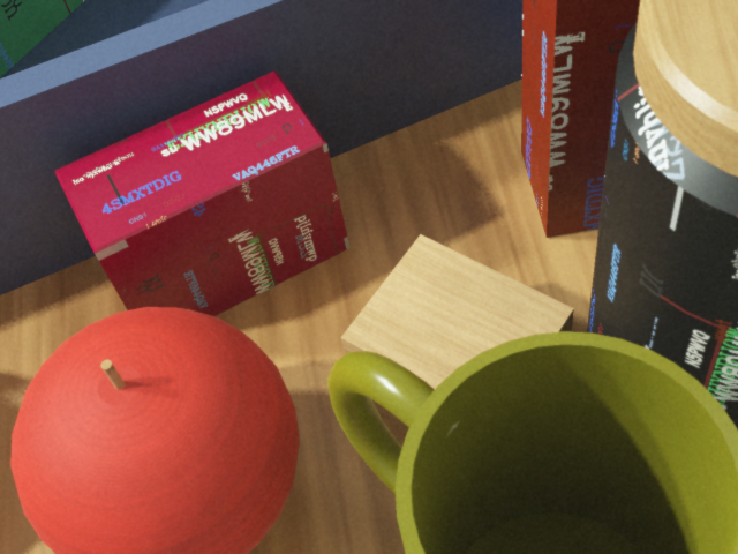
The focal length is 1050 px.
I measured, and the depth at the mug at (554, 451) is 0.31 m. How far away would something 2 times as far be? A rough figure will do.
It works out to 0.62 m.
